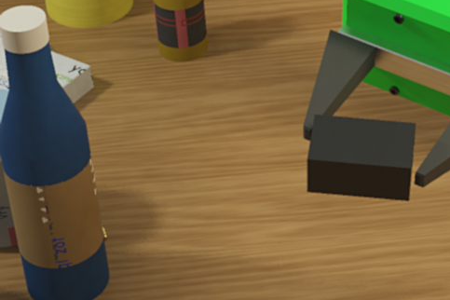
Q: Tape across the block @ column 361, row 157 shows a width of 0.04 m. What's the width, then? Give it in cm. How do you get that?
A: Real size = 4.0 cm (from the question)
There's nothing to calculate: the width is 4.0 cm.
